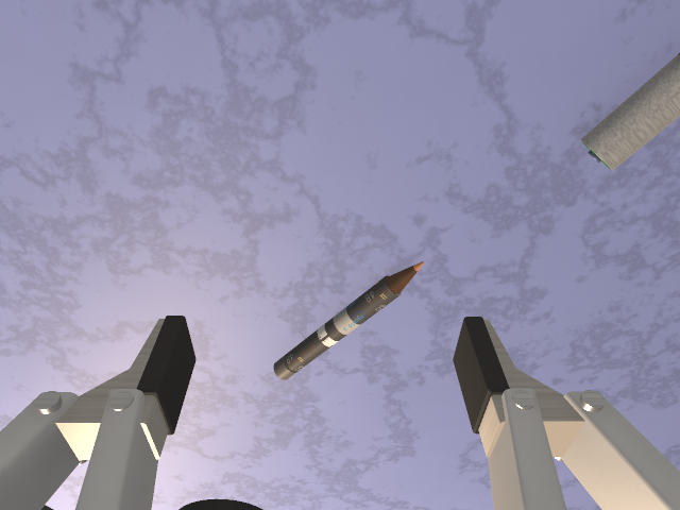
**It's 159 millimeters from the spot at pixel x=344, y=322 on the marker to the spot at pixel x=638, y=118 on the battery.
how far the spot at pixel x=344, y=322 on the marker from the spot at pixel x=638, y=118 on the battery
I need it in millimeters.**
159

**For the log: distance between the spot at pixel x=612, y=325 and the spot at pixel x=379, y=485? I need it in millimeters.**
224

